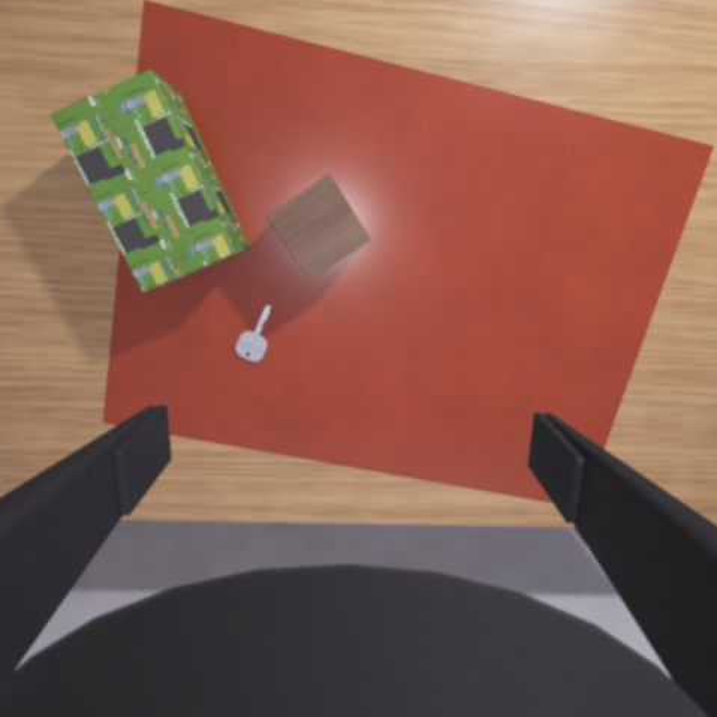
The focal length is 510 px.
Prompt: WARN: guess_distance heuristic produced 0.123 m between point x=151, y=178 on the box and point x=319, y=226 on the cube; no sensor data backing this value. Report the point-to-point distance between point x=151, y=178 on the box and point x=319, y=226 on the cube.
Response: I get 0.129 m.

